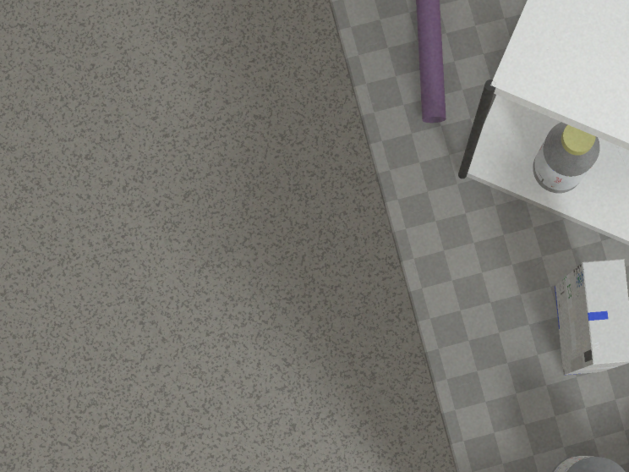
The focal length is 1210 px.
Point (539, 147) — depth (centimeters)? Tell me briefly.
Maybe 123.7 cm.
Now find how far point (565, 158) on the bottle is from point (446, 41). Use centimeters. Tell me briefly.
Somewhere around 22.4 cm.
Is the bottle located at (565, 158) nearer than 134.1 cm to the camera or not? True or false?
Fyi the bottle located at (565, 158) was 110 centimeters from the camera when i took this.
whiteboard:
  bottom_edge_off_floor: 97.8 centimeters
True
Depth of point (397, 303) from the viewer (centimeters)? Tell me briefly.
191.2 cm.
